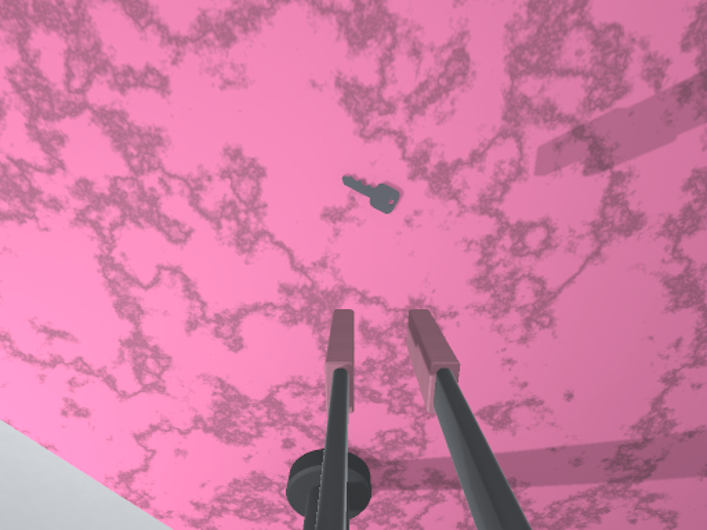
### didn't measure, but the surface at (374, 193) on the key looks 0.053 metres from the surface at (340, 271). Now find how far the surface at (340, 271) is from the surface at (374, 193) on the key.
Roughly 0.067 metres

